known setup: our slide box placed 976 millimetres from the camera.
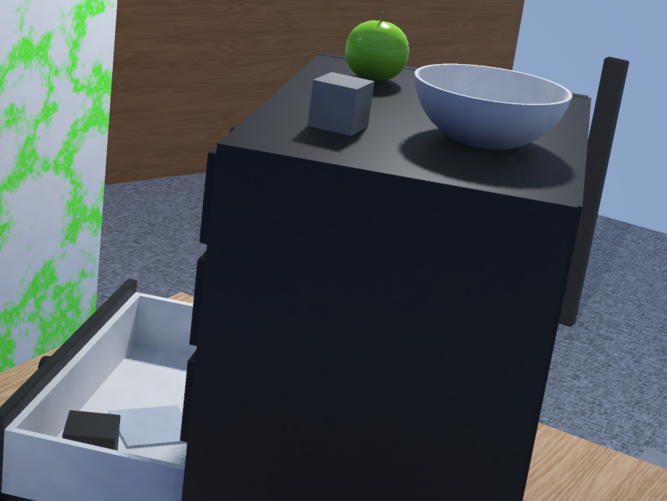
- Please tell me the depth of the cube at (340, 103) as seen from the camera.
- 1169 millimetres
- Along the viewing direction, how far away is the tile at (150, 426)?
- 1425 millimetres
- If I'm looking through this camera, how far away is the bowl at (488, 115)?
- 1141 millimetres
